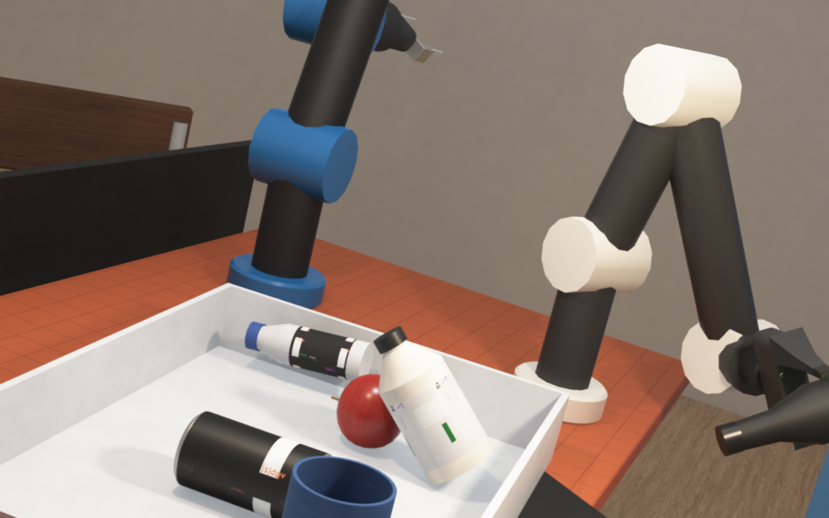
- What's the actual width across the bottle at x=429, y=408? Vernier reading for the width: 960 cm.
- I think there's been a mix-up: it looks like 6.7 cm, not 960 cm.
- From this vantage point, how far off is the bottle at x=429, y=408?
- Around 116.5 cm.
